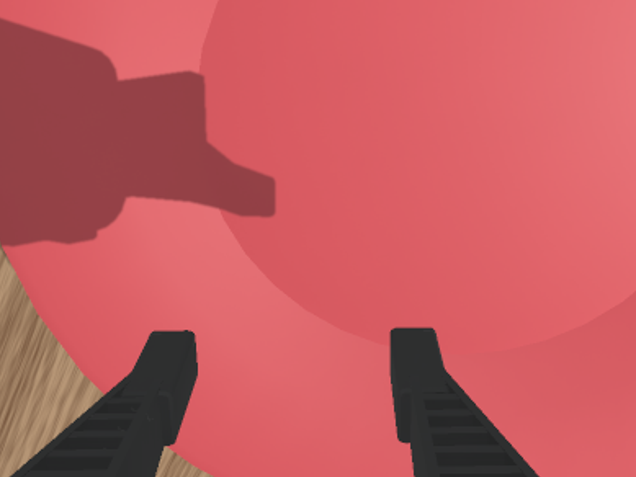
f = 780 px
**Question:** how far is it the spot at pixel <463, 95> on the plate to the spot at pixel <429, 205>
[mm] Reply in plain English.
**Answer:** About 28 mm.

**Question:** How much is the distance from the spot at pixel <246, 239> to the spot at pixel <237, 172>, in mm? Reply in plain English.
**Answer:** It's about 18 mm.

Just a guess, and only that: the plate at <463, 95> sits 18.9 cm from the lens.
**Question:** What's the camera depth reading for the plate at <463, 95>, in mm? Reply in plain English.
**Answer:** About 178 mm from the camera.

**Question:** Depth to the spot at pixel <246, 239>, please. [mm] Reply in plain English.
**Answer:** I'd say 198 mm.

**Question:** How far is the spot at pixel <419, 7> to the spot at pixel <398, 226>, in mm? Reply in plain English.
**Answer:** Roughly 54 mm in a straight line.

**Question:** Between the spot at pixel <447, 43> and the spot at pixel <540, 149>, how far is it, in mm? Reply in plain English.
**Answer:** ~34 mm

